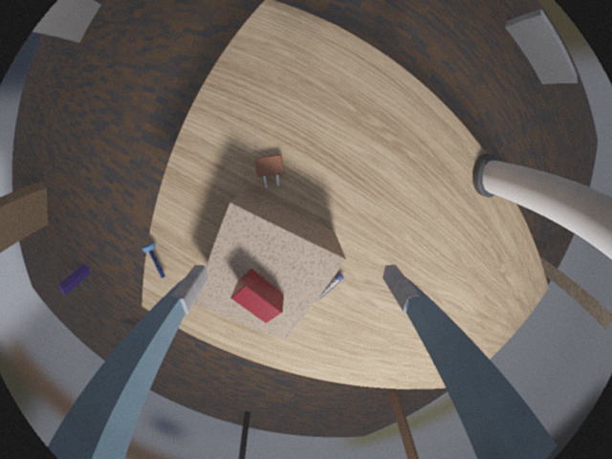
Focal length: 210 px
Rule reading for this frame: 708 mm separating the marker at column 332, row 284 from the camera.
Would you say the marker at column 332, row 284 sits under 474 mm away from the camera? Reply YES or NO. NO
